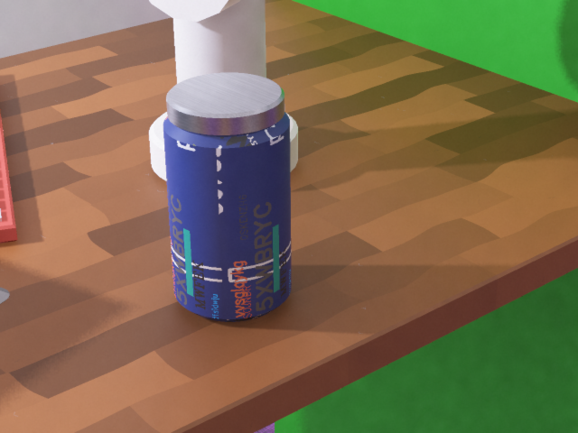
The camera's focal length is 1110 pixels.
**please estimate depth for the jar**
Around 67.5 cm.

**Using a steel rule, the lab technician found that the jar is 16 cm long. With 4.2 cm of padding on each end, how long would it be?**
24.4 cm.

